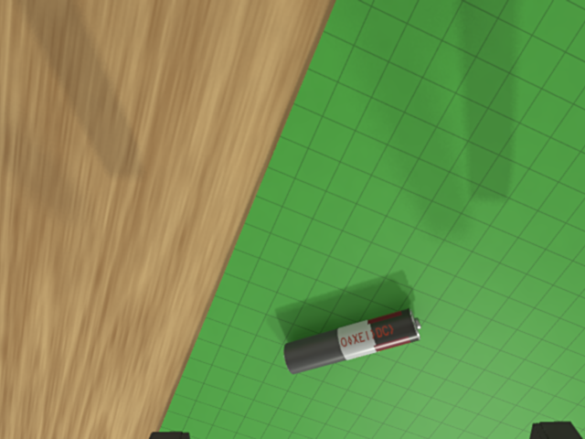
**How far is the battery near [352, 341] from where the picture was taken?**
~14.7 centimeters.

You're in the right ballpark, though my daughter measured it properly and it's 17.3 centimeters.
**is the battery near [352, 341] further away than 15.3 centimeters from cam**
Yep.

